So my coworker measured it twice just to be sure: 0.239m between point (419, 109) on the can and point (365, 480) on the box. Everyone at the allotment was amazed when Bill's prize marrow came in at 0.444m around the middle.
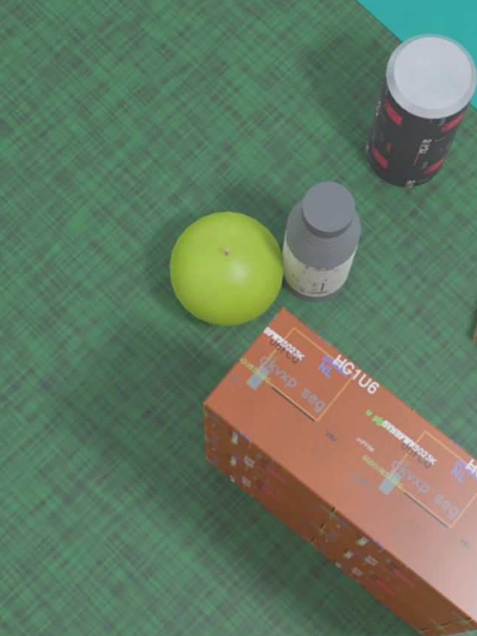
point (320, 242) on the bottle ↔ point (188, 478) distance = 0.185m
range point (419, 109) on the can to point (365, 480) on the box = 0.239m
